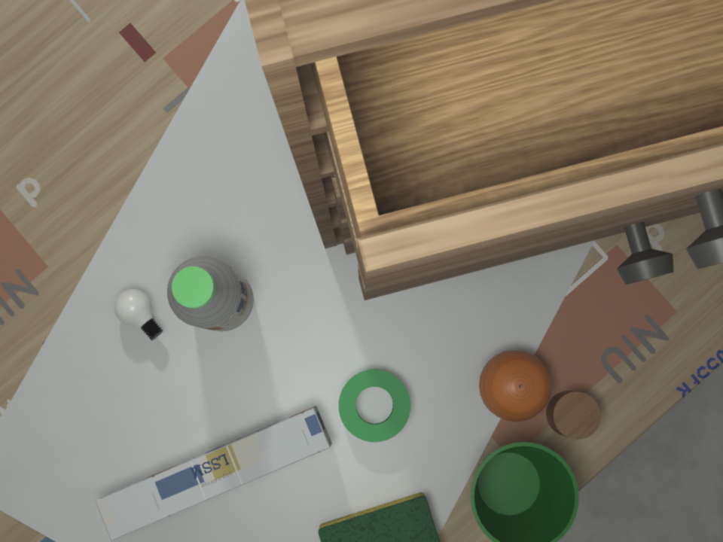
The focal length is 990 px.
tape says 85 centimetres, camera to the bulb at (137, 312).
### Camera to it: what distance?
85 centimetres.

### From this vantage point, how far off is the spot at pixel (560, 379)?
87.4 centimetres.

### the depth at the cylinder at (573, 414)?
83.7 centimetres.

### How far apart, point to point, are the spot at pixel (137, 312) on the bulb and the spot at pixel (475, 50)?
49 centimetres.

